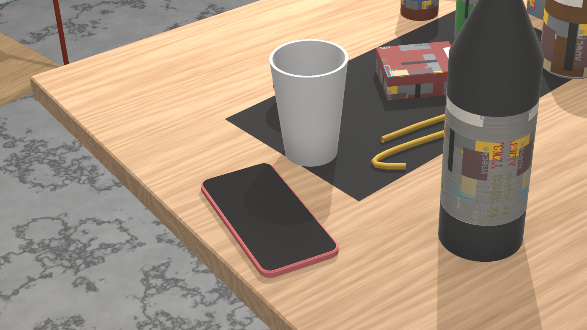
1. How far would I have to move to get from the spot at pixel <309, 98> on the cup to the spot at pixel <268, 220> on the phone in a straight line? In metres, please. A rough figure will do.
0.12 metres
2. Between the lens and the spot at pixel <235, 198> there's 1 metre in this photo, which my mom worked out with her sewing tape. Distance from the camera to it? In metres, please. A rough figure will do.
1 metre
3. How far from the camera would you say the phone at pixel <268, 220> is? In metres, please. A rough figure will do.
0.97 metres
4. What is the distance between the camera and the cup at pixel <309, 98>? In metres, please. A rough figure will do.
1 metre
